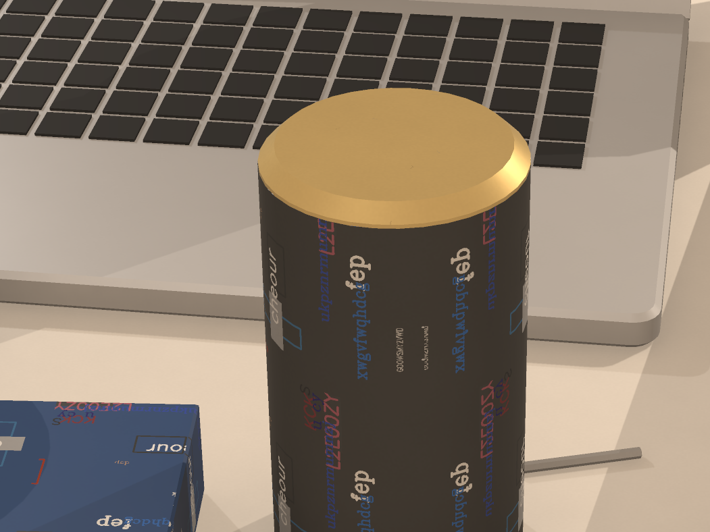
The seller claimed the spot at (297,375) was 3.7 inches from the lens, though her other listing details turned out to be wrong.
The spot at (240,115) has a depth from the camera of 32.4 inches.
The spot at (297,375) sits 22.9 inches from the camera.
